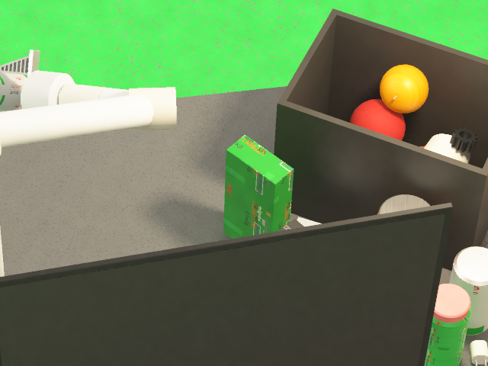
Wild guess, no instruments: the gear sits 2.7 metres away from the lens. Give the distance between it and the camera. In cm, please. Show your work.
Physical size ~ 3.5 cm
Endpoints: (451, 135), (475, 143)
Size in the image = sqrt((475 - 451)**2 + (143 - 135)**2) = 25 px
Focal length ~ 1860 px
Distance from the camera = focal length * physical size / size in the image = 1860 * 3.5 / 25 = 260.4 cm
